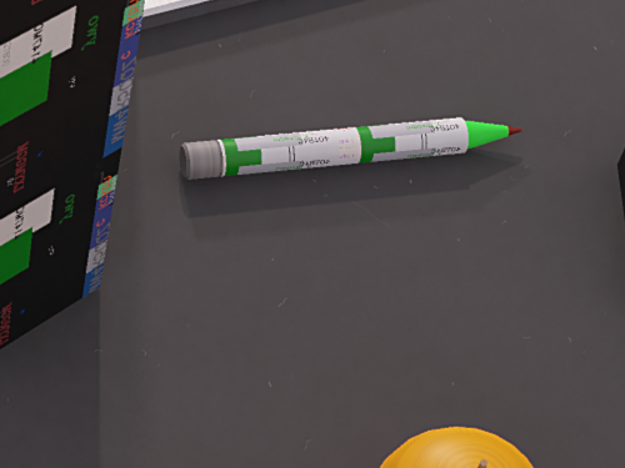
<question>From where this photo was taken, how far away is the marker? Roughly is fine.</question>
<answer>Around 0.82 m</answer>
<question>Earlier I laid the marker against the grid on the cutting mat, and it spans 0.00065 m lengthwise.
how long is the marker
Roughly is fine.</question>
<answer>That 0.00065 m doesn't fit this picture. I'd estimate 0.14 m.</answer>
